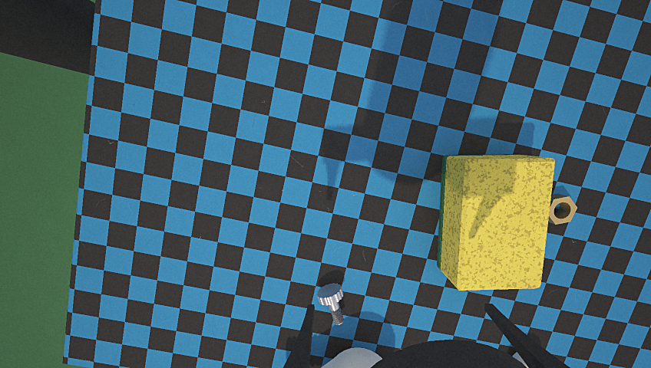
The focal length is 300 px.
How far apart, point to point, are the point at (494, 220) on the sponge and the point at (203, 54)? About 21.8 centimetres.
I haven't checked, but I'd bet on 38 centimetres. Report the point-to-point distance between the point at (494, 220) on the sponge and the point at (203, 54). About 21.8 centimetres.
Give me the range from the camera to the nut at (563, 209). About 22.4 centimetres.
